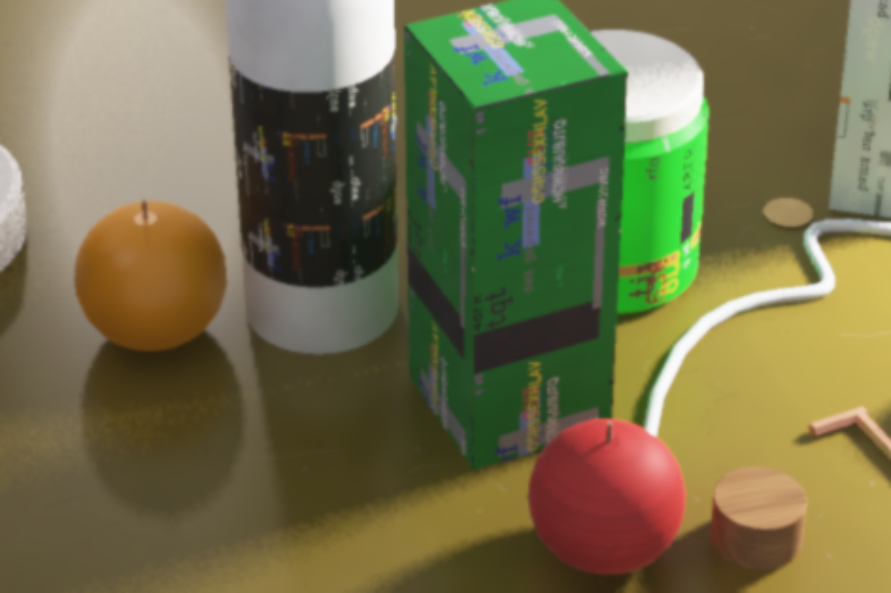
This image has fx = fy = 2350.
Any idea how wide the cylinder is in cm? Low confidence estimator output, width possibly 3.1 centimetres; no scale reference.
3.9
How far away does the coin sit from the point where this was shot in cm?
121.3
